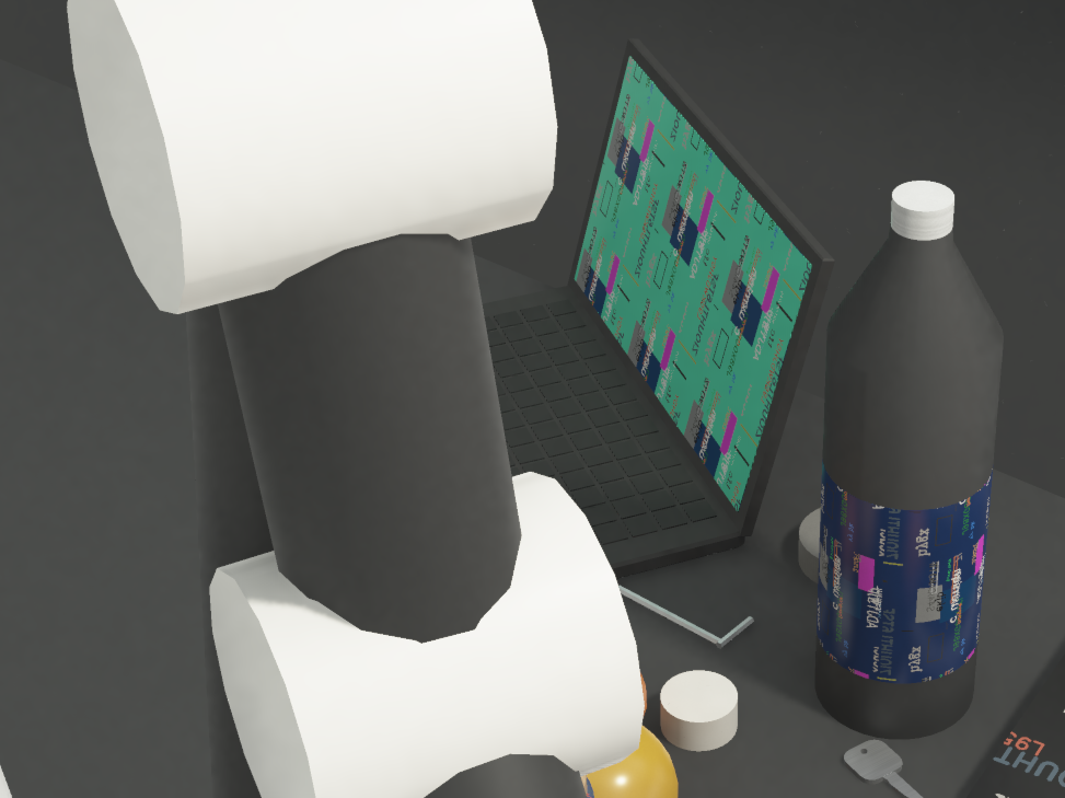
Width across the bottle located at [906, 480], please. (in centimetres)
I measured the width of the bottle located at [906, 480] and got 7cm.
7 cm.
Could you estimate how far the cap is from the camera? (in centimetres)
Approx. 103.2 cm.
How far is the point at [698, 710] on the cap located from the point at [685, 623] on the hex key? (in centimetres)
Approx. 7.7 cm.
